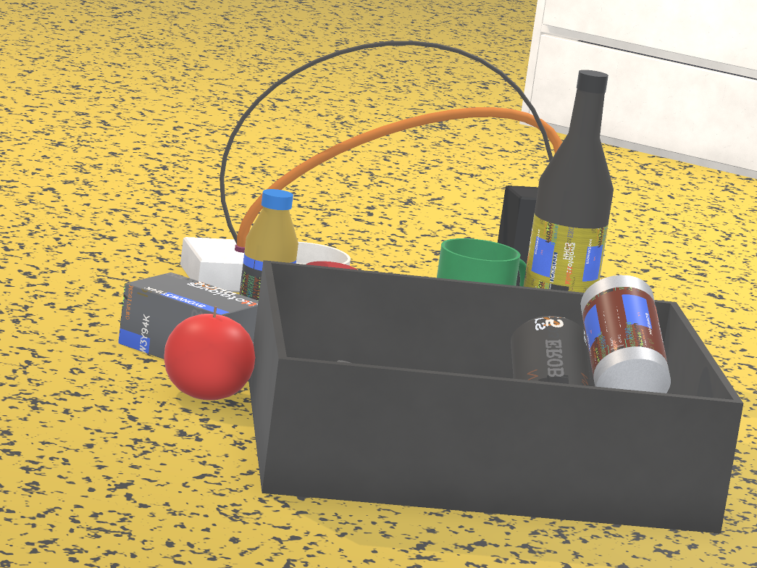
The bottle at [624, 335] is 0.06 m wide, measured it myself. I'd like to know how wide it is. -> 0.06 m.
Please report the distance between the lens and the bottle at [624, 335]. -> 2.15 m.
